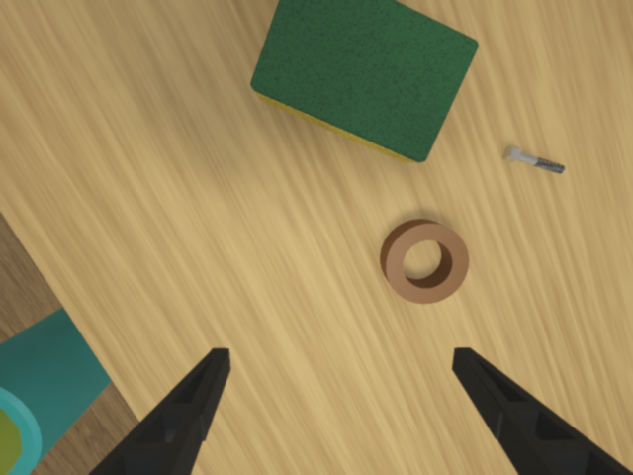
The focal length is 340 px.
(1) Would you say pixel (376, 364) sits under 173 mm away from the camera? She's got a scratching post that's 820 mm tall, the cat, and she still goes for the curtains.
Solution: nope
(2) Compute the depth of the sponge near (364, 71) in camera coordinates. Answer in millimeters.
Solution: 178 mm
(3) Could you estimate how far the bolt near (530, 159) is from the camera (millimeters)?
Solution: 219 mm
